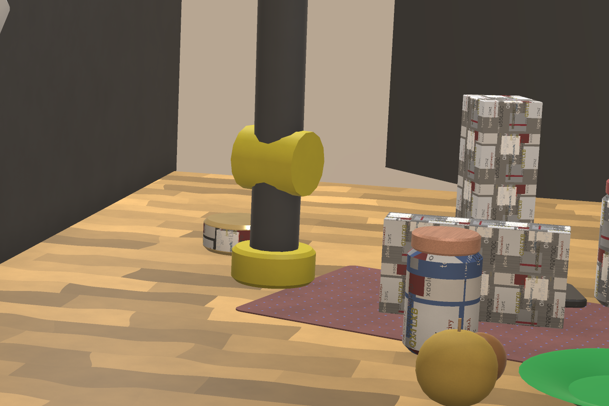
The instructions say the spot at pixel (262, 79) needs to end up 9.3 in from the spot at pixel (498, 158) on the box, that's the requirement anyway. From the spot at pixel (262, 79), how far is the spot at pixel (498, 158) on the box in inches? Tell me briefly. 12.5 in or so.
